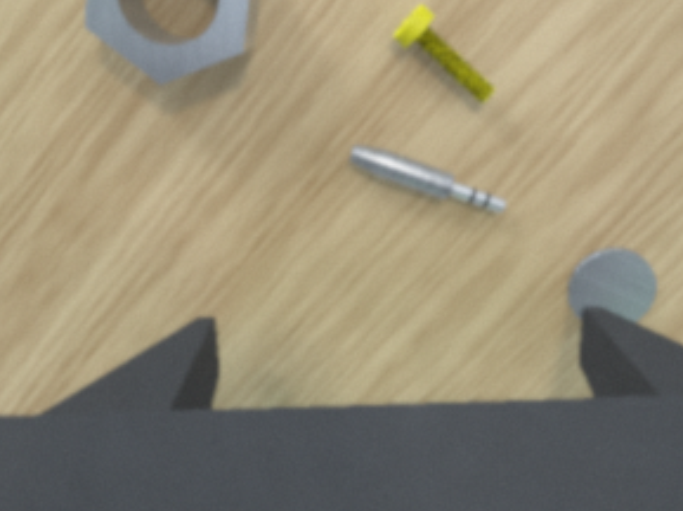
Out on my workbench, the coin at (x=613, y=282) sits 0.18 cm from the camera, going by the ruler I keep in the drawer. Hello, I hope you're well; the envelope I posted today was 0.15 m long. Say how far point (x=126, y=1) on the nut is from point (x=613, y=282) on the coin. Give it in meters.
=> 0.13 m
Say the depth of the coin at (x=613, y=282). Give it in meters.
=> It looks closer to 0.177 m, so I'd double-check that 0.18 cm.
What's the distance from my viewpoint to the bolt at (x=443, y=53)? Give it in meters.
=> 0.154 m
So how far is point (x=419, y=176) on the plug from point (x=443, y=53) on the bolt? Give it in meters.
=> 0.028 m
